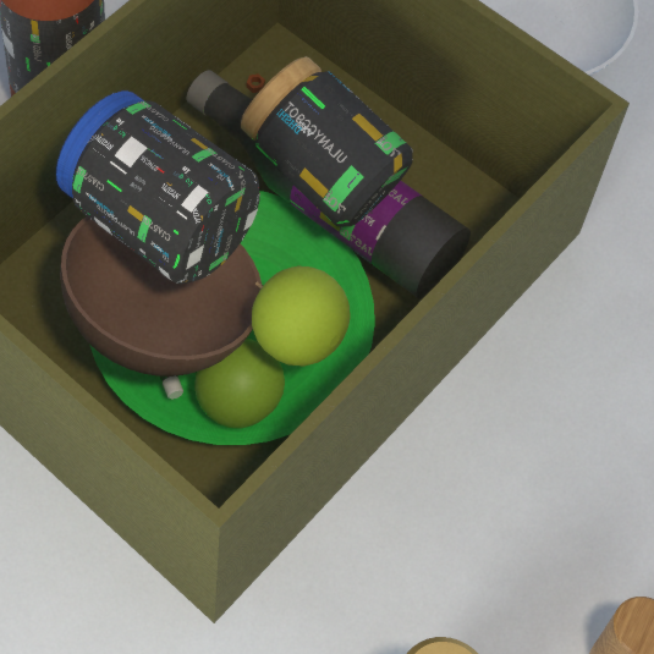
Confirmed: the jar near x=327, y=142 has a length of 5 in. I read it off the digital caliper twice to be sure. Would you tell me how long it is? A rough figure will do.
5 in
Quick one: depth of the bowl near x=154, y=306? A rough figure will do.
52 in
